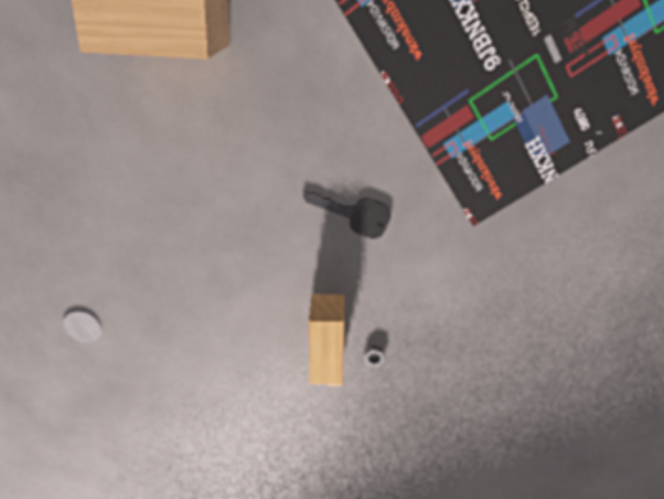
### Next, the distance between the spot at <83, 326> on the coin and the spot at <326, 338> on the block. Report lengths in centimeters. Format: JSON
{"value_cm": 16.9}

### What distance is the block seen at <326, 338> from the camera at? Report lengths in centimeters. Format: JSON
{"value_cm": 33.7}

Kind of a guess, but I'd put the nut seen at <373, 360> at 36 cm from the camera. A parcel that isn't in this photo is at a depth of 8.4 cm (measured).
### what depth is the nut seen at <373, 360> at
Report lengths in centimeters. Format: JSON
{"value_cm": 38}

